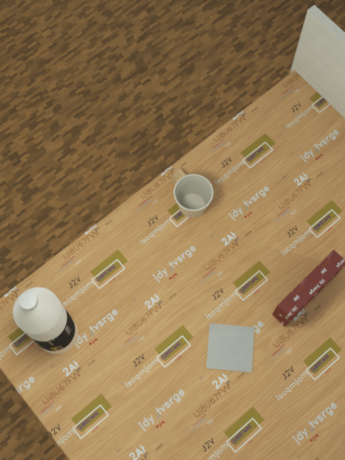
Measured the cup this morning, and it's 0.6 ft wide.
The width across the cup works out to 0.6 ft.
